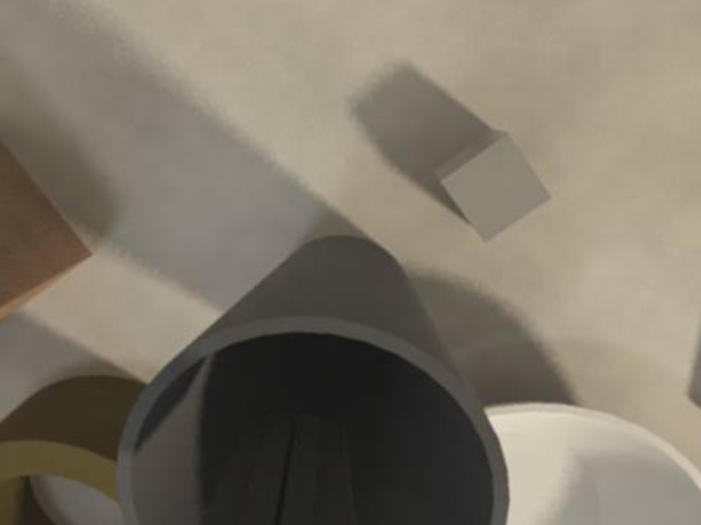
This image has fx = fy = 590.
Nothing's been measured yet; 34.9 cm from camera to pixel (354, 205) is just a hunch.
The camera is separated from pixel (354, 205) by 21.5 cm.
